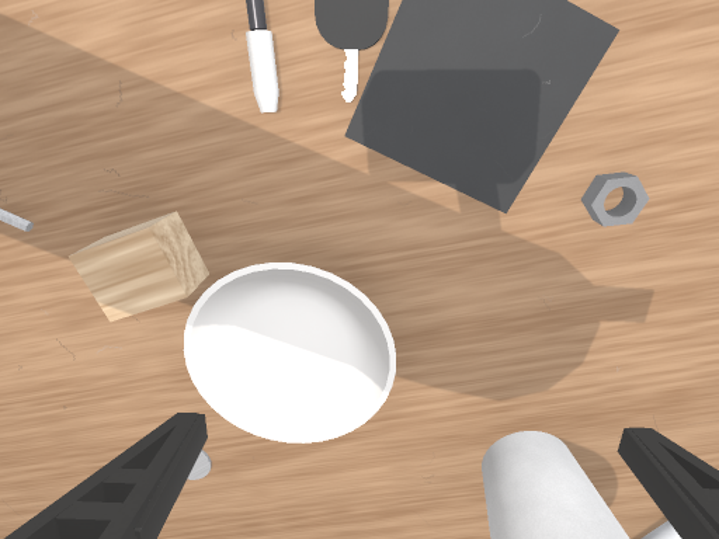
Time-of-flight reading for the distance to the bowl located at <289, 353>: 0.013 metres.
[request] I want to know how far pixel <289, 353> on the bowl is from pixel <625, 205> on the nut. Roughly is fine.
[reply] about 0.16 metres
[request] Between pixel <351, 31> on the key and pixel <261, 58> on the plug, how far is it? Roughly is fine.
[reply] about 0.03 metres
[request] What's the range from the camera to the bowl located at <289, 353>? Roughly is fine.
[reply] I think there's been a mix-up: it looks like 0.21 metres, not 0.013 metres.
